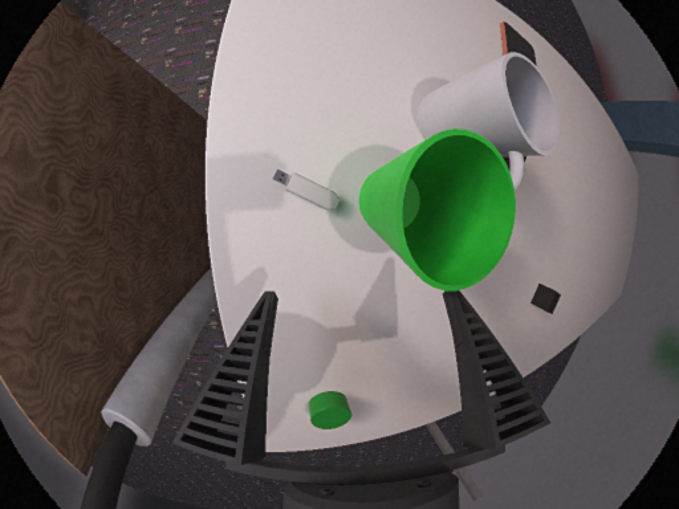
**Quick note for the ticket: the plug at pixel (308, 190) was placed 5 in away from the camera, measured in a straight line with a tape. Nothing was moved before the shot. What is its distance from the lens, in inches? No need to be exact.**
5 in

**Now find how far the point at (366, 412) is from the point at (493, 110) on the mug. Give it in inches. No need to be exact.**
10 in

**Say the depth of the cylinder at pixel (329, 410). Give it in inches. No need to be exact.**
6 in

